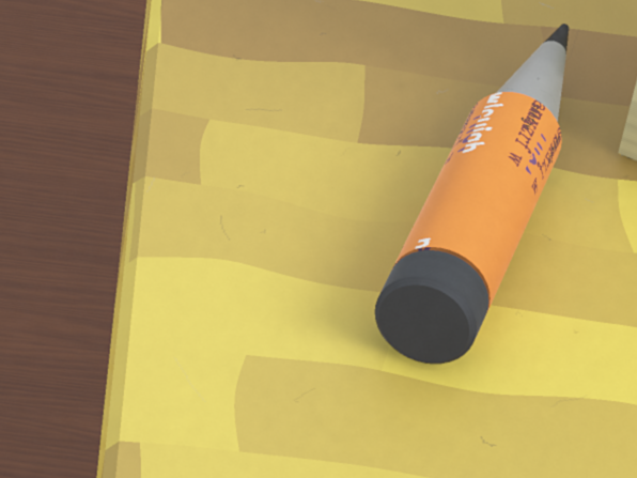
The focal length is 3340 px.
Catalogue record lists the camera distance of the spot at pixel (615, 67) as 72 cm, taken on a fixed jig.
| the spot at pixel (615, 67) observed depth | 72 cm |
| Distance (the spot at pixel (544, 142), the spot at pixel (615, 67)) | 6.1 cm |
